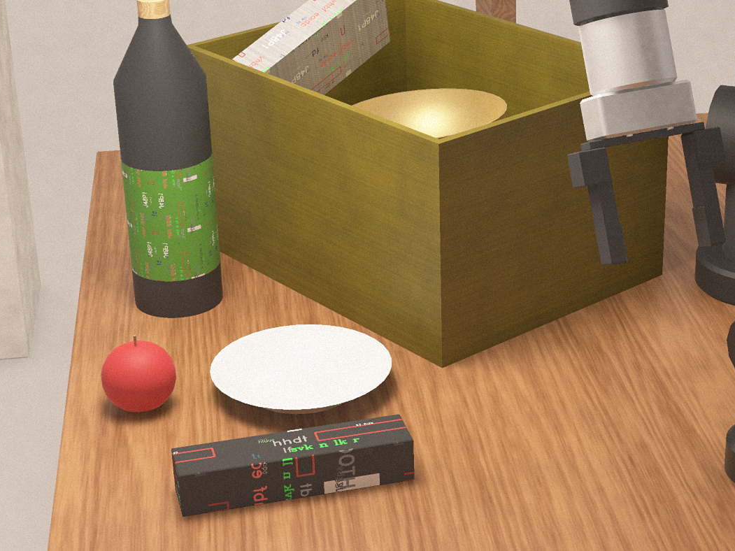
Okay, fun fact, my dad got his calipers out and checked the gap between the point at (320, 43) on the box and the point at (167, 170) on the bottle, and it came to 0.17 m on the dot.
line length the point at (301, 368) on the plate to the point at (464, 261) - 0.13 m
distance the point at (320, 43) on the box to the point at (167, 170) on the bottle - 0.17 m
